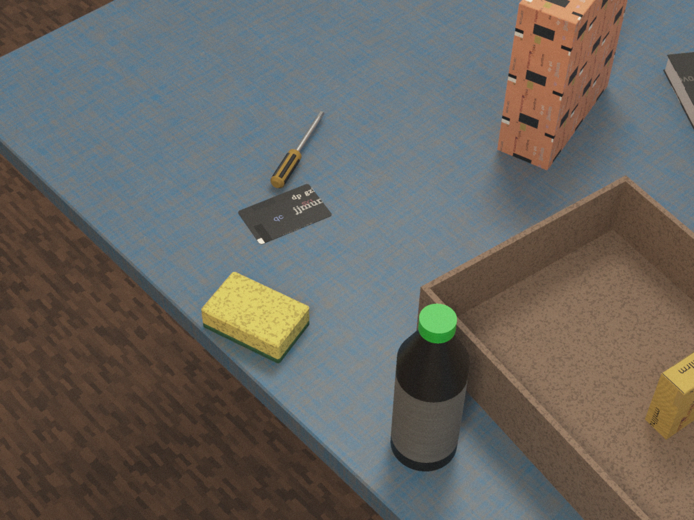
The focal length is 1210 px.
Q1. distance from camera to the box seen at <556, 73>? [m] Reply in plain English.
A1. Close to 1.23 metres.

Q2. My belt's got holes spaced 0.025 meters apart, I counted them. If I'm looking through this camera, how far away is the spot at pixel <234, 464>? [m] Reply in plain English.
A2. The depth is 1.998 metres.

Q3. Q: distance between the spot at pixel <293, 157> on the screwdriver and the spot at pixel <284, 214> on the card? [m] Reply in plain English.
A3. Around 0.072 metres.

